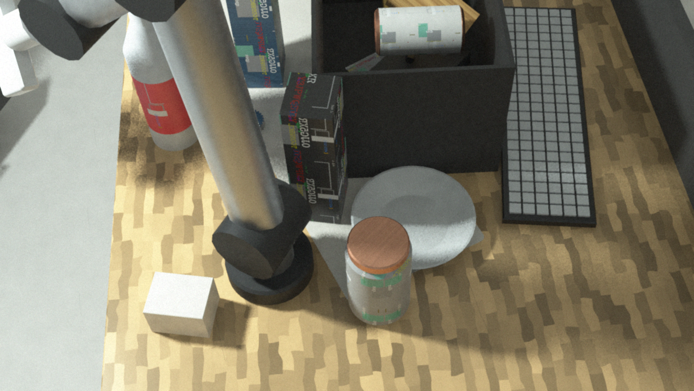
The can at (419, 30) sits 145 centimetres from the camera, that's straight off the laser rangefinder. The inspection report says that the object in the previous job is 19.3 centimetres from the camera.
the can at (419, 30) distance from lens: 145 centimetres
